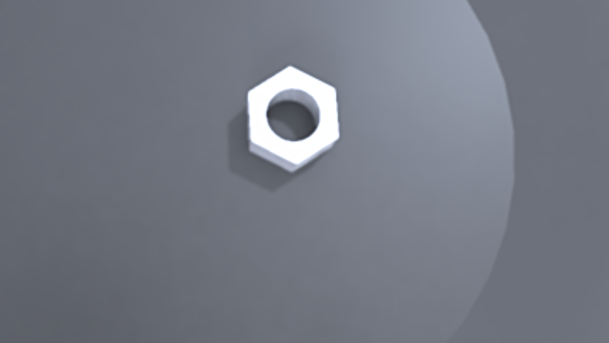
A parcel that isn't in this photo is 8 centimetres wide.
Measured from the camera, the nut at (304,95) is 19.6 centimetres away.
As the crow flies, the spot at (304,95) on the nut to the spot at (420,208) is 3.8 centimetres.
